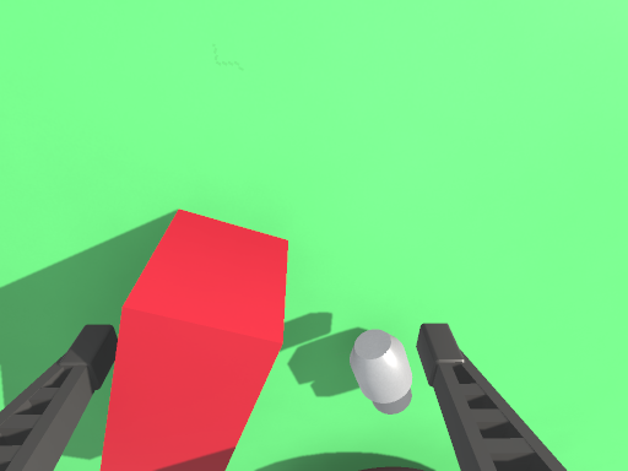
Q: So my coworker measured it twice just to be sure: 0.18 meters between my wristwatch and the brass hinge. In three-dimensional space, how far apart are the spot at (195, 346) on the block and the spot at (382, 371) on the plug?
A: ~0.07 meters.
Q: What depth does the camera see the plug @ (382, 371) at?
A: ~0.14 meters.
